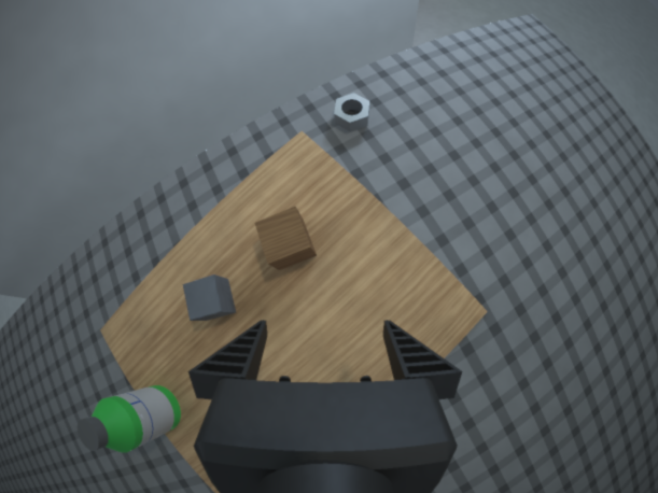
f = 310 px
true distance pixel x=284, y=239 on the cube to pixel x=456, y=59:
35 cm
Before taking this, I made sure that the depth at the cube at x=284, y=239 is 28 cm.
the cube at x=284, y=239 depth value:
28 cm
